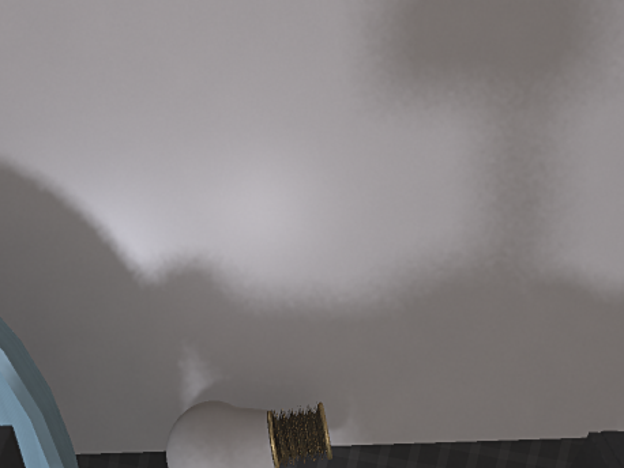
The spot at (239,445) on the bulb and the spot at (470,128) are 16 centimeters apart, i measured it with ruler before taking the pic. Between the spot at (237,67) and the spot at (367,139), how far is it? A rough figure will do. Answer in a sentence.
I get 6 centimeters.
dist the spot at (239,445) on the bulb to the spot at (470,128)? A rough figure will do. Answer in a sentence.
It comes to 16 centimeters.
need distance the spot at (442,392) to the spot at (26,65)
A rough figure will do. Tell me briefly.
Straight line: 23 centimeters.
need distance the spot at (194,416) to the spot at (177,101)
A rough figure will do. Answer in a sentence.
I get 13 centimeters.
